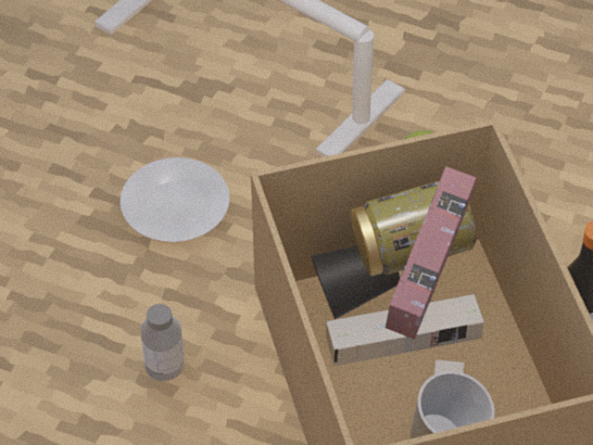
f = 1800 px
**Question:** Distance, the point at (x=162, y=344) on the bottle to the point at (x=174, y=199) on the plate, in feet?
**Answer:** 0.9 feet

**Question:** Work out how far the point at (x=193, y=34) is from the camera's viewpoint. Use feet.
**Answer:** 8.3 feet

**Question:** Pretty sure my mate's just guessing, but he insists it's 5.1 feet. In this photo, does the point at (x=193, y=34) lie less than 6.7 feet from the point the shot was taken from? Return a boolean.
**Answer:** false

